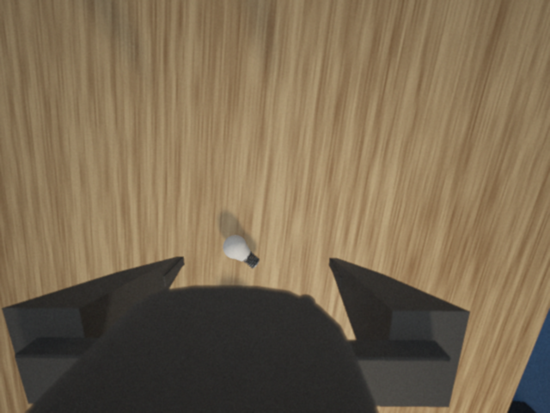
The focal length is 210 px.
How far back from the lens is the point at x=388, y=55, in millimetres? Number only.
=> 166
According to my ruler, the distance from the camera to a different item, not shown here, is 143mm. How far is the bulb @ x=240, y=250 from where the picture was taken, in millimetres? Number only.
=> 178
